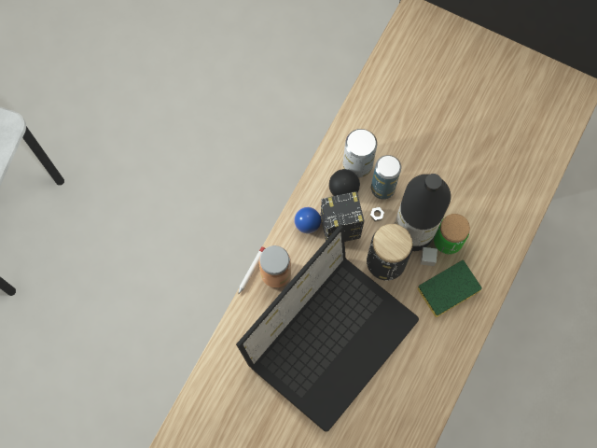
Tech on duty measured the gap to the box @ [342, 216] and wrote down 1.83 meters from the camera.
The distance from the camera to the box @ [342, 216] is 1.83 meters.
